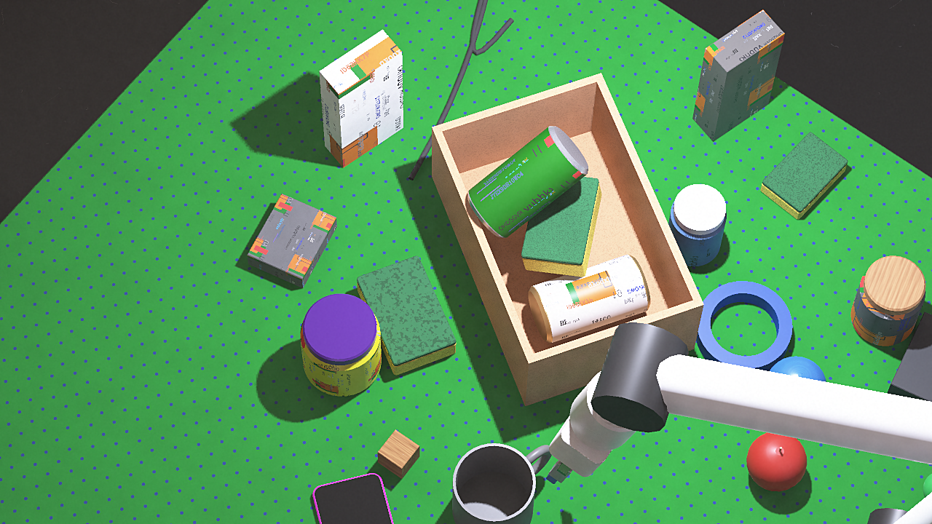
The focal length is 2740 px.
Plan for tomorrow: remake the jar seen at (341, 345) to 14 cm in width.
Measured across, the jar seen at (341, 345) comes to 9 cm.
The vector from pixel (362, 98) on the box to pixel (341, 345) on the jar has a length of 28 cm.
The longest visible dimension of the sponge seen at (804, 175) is 9 cm.
